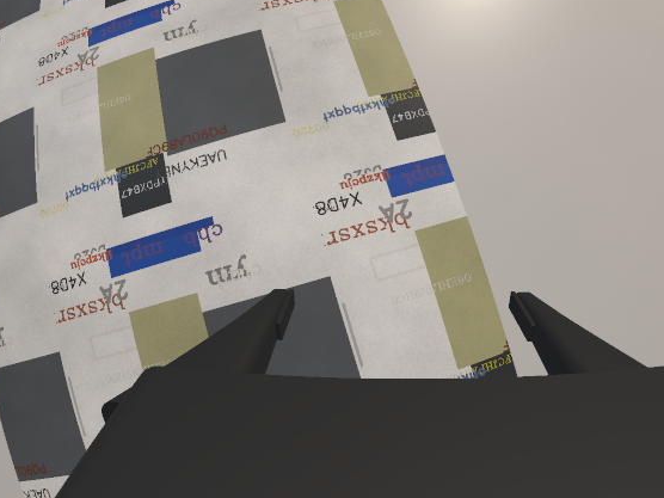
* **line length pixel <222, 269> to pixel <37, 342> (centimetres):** 9
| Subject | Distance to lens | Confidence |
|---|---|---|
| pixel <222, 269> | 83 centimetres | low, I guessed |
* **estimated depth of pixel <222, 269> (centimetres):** 17
